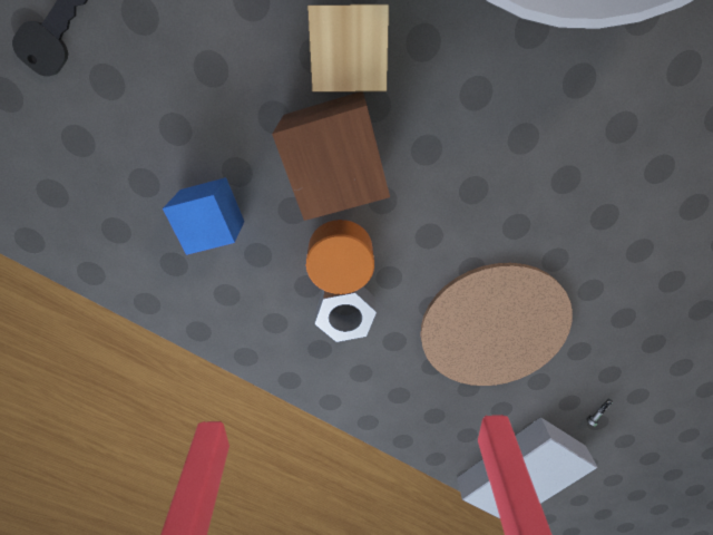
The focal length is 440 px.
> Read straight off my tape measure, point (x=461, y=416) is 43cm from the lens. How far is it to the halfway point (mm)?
That comes to 215 millimetres.
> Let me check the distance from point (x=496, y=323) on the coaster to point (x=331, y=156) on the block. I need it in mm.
It comes to 210 millimetres.
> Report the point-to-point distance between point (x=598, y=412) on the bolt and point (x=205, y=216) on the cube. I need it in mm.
I get 400 millimetres.
